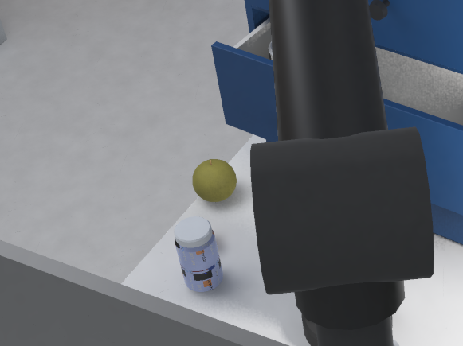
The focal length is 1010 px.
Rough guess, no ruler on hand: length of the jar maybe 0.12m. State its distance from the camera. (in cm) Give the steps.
Physical size ≈ 11.9 cm
Edges: (189, 217), (207, 290)
Size in the image = √((207 − 189)² + (290 − 217)²) = 75 px
Distance from the camera = focal length × physical size ÷ size in the image = 1010 × 11.9 ÷ 75 = 160.3 cm
